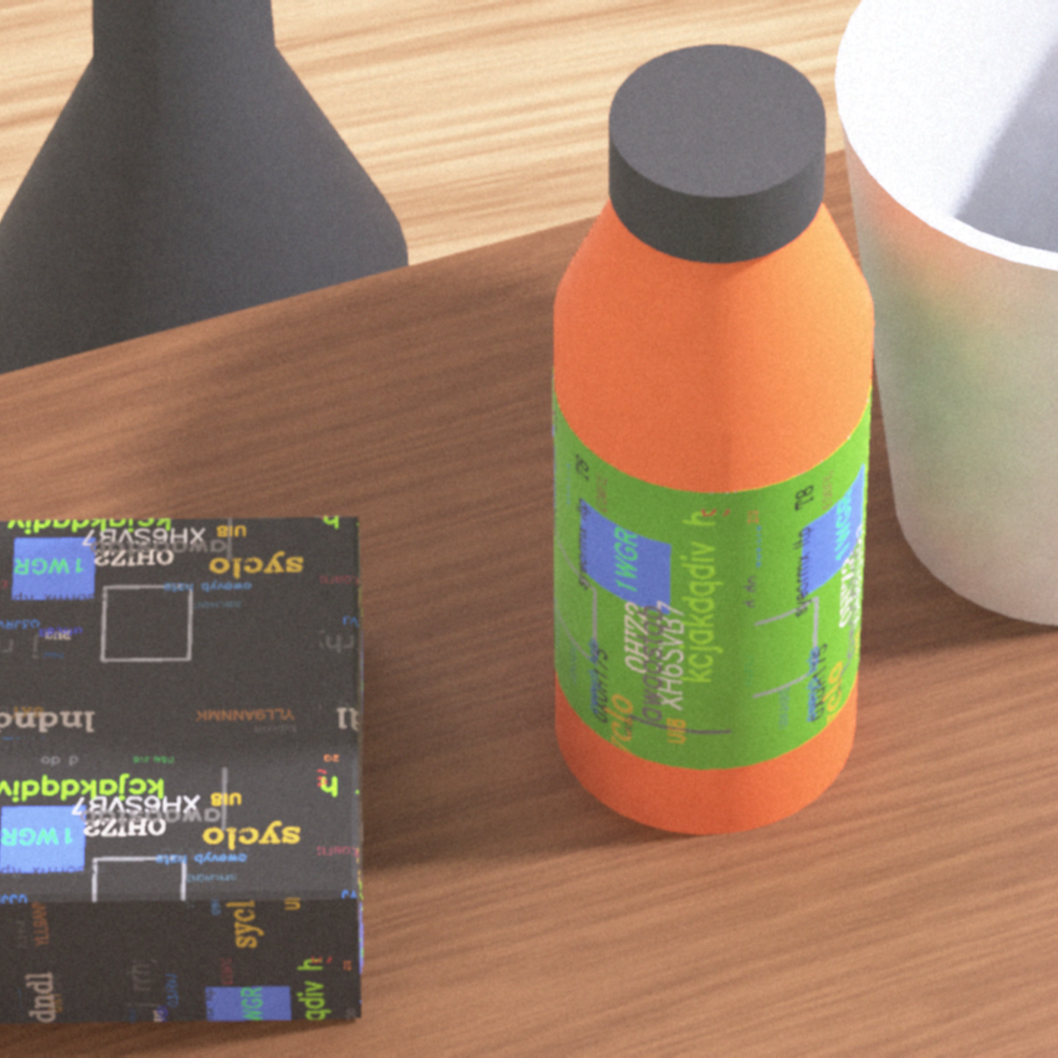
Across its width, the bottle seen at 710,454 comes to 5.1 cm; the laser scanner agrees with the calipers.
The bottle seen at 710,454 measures 5.1 cm across.
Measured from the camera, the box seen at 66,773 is 116.2 cm away.
